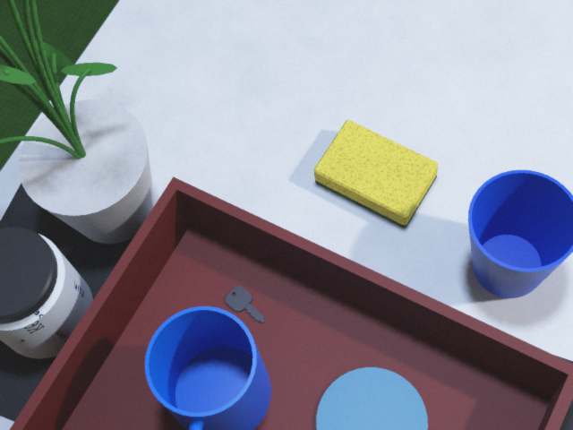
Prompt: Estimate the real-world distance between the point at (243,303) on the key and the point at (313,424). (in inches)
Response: 5 in

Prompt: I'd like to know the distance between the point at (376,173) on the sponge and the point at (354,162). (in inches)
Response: Close to 0.9 in.

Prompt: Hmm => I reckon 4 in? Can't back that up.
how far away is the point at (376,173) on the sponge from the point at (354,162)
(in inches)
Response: Around 0.9 in, point to point.

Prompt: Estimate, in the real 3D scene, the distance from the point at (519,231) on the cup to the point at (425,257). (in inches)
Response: 3.4 in

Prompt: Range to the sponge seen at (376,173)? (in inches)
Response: Approximately 33.2 in.

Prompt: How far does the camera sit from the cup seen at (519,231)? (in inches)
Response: Roughly 32.3 in from the viewpoint.

